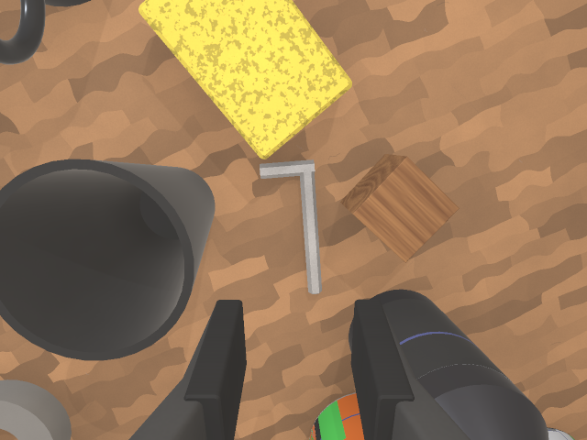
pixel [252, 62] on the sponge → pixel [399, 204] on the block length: 10 centimetres
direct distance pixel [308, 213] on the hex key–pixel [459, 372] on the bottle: 11.2 centimetres
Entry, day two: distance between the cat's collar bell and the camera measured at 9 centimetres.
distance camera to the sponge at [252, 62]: 18.5 centimetres
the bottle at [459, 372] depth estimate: 15.9 centimetres
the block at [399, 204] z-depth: 19.5 centimetres
